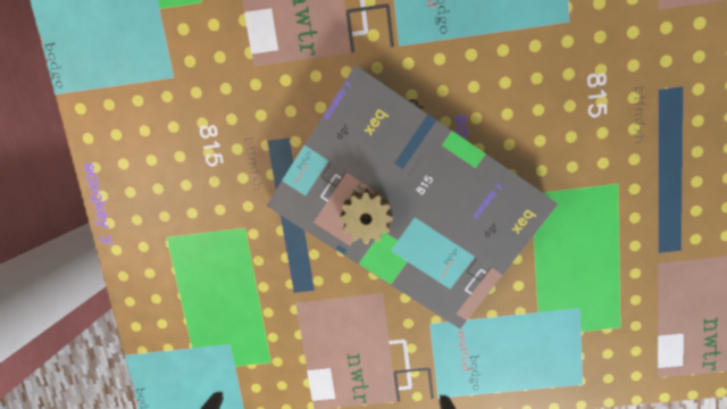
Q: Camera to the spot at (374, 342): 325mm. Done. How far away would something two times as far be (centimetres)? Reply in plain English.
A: That comes to 65 cm.
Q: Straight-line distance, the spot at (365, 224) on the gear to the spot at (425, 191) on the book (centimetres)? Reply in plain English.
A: I get 4 cm.
